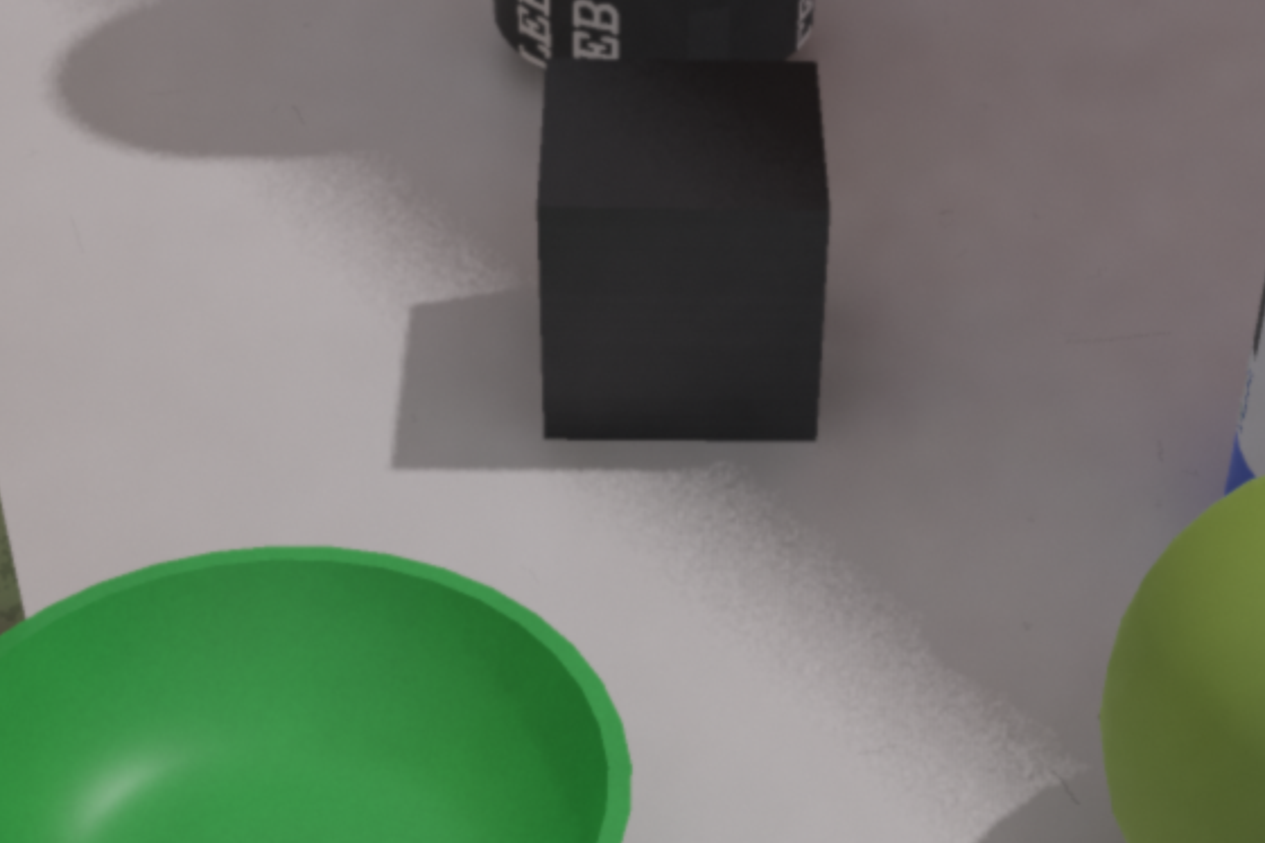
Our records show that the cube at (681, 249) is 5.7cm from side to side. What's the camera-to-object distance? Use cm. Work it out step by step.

True size = 5.7 cm (given)
Edge pixels: (538, 248), (827, 251)
Apparent size = sqrt((827 - 538)^2 + (251 - 248)^2) = 289 px
Focal length ≈ 2610 px
Depth = focal length * true size / apparent size = 2610 * 5.7 / 289 = 51.5 cm
